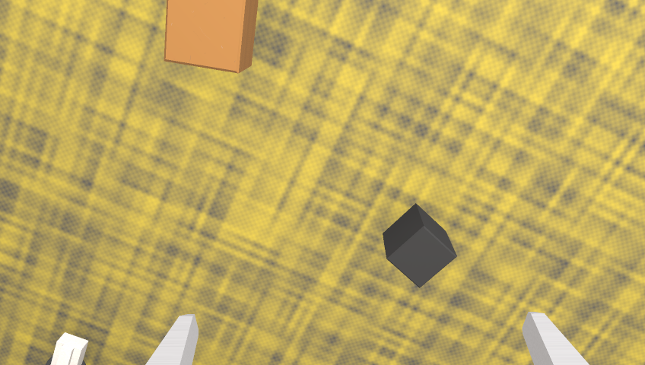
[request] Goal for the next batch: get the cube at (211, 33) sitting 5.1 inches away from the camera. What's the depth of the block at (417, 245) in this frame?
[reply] 7.3 inches
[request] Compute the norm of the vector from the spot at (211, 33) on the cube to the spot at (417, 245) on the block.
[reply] 4.1 inches
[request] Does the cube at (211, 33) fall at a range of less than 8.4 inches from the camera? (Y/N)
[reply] Y
